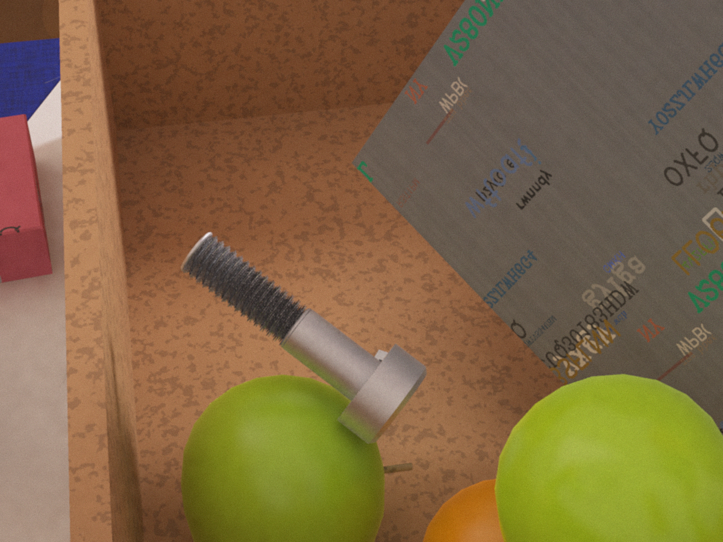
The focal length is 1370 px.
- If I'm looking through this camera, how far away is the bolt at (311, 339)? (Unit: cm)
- 42.4 centimeters
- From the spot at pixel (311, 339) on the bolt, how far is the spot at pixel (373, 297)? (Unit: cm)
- 14.6 centimeters
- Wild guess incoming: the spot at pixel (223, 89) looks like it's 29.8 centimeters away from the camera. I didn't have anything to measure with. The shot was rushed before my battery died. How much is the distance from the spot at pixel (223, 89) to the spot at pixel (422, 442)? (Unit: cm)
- 21.6 centimeters
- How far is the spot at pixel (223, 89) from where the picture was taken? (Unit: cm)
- 64.2 centimeters
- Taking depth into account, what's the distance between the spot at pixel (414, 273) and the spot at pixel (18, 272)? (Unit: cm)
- 16.7 centimeters
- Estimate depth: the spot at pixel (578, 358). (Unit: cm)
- 46.5 centimeters
